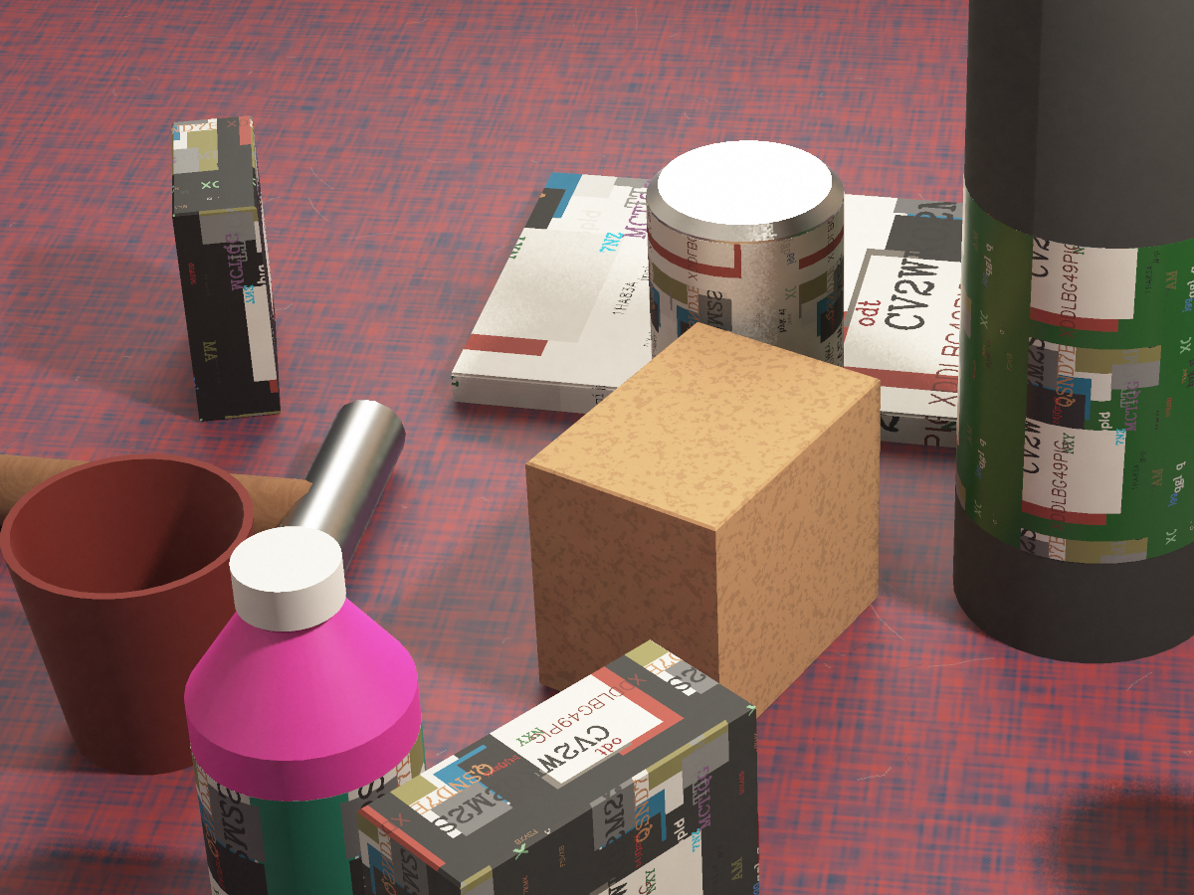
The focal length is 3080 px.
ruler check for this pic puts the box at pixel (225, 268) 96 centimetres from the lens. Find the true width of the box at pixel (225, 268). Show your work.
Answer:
Depth: about 96.0 cm (from the question)
Endpoints: (180, 273), (268, 263)
Span in the image = sqrt((268 - 180)^2 + (273 - 263)^2) = 89 px
Actual span = depth * span in the image / focal length = 96.0 * 89 / 3080 = 2.8 cm
